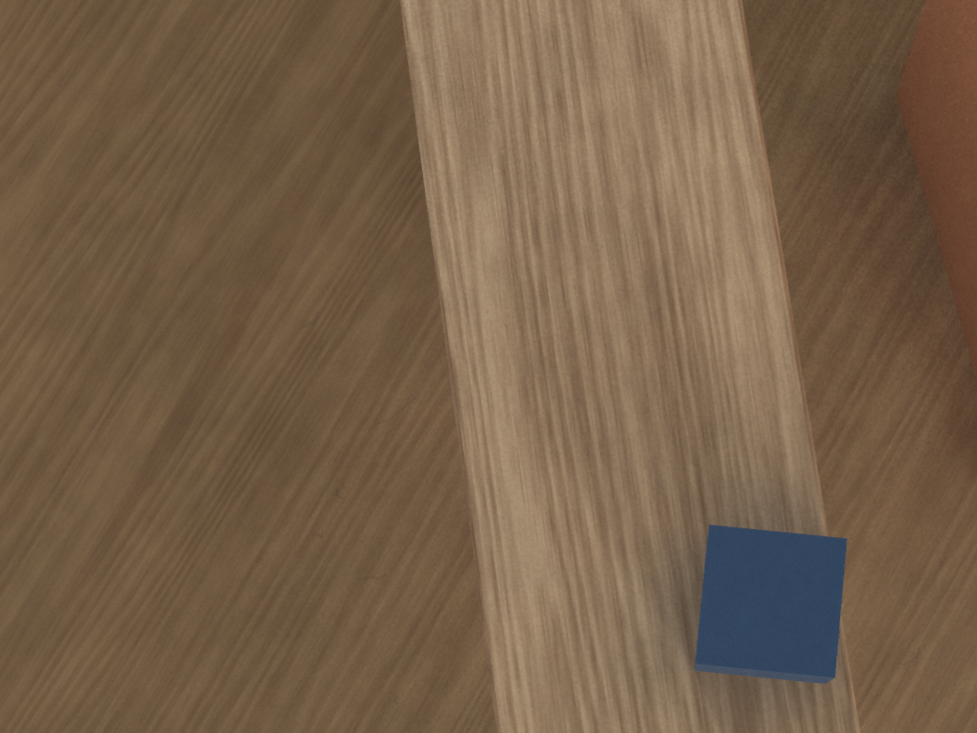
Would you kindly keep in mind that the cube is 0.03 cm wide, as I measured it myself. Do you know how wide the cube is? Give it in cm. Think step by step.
0.03 cm can't be right, so I'll go by the picture.
Distance ~ 46.1 cm
Endpoints: (702, 597), (840, 611)
Apparent span = sqrt((840 - 702)**2 + (611 - 597)**2) = 139 px
Focal length ~ 2170 px
Physical span = distance * apparent span / focal length = 46.1 * 139 / 2170 = 3.0 cm
